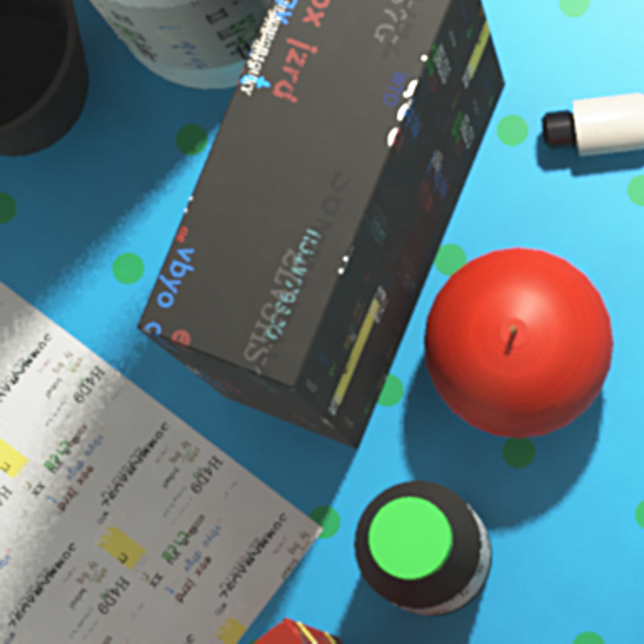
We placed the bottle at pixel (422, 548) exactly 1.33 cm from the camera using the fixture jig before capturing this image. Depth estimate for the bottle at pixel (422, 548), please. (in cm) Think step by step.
1.33 cm can't be right, so I'll go by the picture.
Actual span ≈ 4.7 cm
Edge pixels: (378, 593), (466, 506)
Apparent span = √((466 - 378)² + (593 - 506)²) = 124 px
Focal length ≈ 3500 px
Distance from the camera = focal length × actual span / apparent span = 3500 × 4.7 / 124 = 132.7 cm
